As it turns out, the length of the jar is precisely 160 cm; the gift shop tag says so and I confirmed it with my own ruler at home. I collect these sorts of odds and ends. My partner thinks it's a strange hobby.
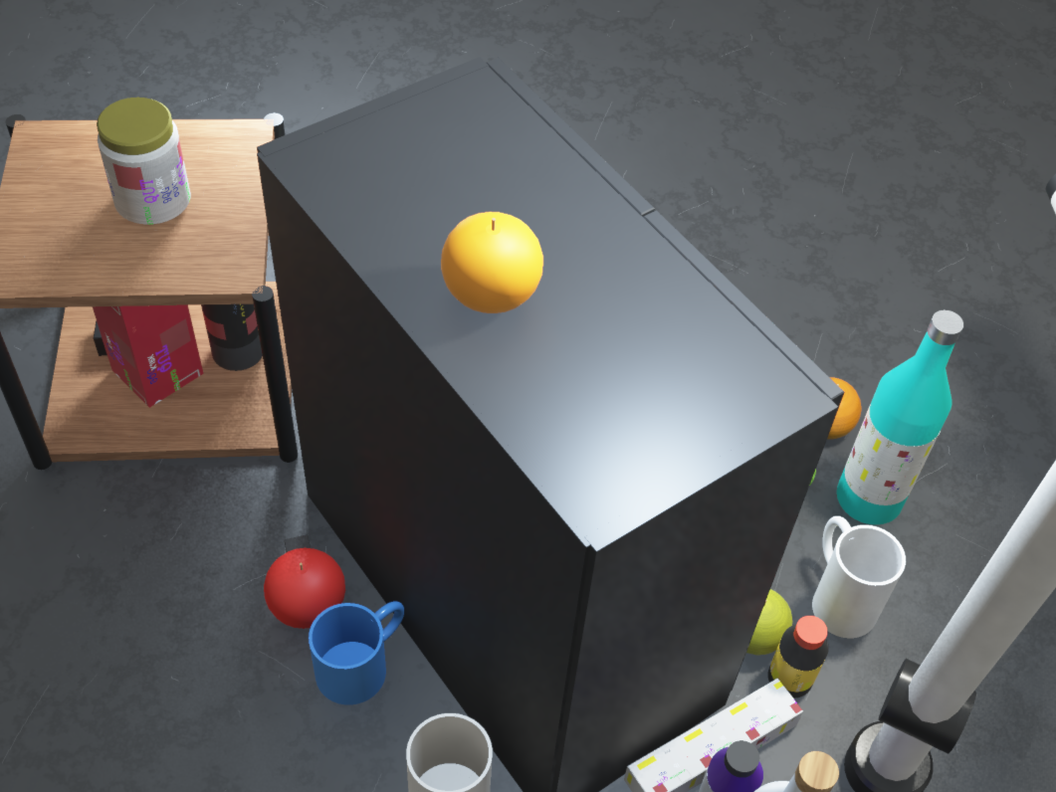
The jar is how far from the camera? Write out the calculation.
160 cm can't be right, so I'll go by the picture.
True size: about 12.0 cm
Edges: (128, 98), (159, 222)
Size in pixels = sqrt((159 - 128)^2 + (222 - 98)^2) = 128 px
Focal length: about 1360 px
Distance from the camera = focal length * true size / size in pixels = 1360 * 12.0 / 128 = 127.5 cm
